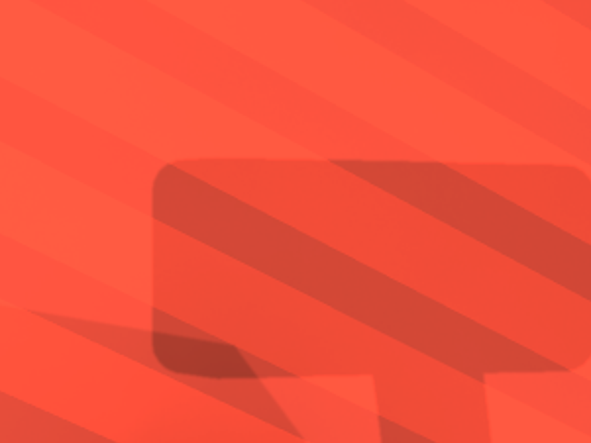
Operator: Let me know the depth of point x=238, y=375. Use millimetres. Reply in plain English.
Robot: The depth is 168 mm.
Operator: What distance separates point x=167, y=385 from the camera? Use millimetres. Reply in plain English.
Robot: 163 mm.
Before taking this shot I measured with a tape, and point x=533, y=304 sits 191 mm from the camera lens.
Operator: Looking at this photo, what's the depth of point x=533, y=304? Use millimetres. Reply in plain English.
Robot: The depth is 191 mm.
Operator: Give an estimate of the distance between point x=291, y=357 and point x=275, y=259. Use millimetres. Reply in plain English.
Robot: Straight line: 17 mm.
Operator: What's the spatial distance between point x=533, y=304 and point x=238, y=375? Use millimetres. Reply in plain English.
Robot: Straight line: 58 mm.
